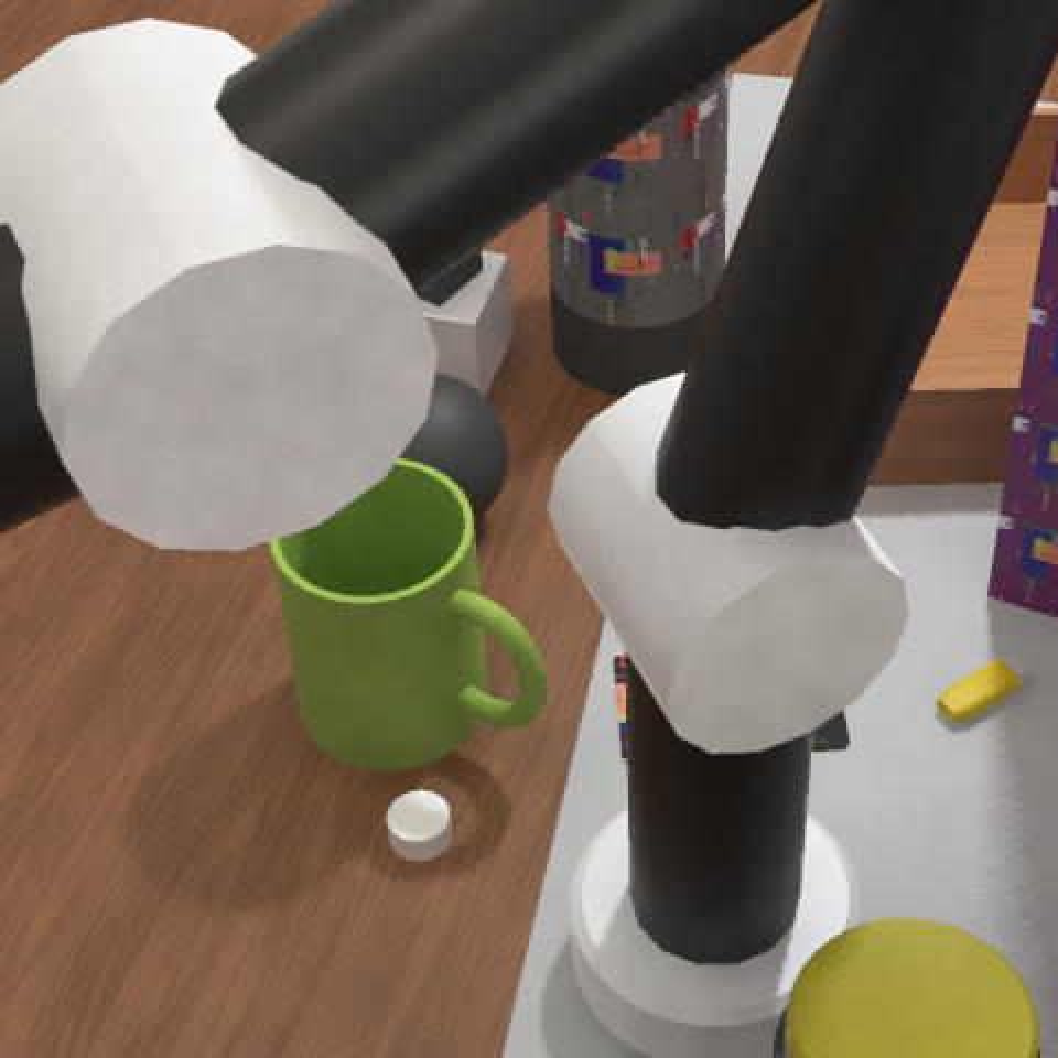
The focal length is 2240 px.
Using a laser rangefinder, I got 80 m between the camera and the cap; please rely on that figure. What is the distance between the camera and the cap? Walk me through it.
80 m can't be right, so I'll go by the picture.
Real size ≈ 2.2 cm
Endpoints: (389, 826), (450, 826)
Size in the image = 450 − 389 = 61 px
Distance = focal length × real size ÷ size in the image = 2240 × 2.2 ÷ 61 = 80.8 cm
